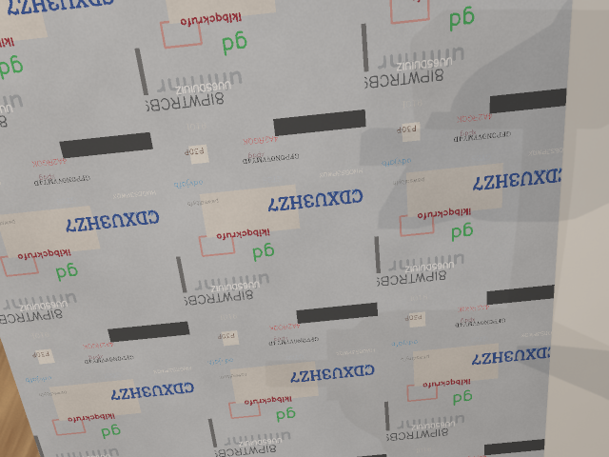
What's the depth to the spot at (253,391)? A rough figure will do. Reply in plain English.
The camera is 22 cm from the spot at (253,391).

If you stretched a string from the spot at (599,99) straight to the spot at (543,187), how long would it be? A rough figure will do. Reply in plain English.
Looks like 3 cm.

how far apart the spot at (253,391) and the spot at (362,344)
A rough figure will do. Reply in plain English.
Just about 5 cm.

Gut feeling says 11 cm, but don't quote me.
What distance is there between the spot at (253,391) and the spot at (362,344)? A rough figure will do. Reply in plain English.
~5 cm

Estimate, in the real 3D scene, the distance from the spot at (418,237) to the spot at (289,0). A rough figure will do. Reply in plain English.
Estimated: 9 cm.

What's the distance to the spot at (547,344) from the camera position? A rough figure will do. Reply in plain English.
It's roughly 21 cm from the lens.

